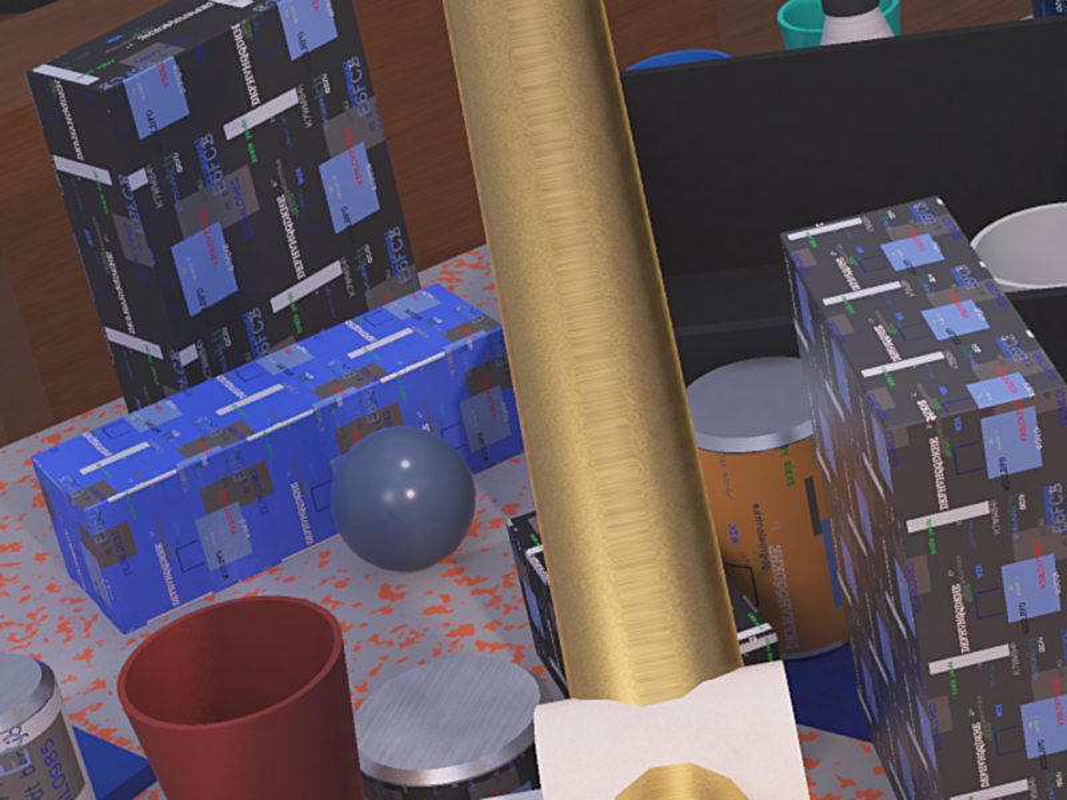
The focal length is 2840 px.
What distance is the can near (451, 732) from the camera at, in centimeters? 112.8
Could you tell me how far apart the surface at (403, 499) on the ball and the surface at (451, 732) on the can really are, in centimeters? 16.8
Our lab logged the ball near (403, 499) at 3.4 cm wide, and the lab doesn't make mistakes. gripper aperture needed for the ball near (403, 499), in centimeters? 3.4
